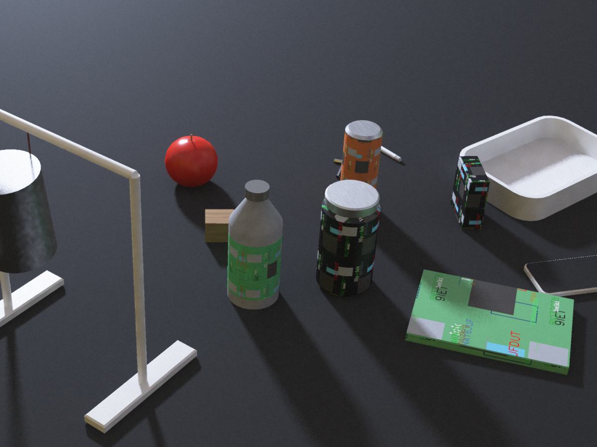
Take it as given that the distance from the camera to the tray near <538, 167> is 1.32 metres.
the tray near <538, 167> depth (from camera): 1.32 metres.
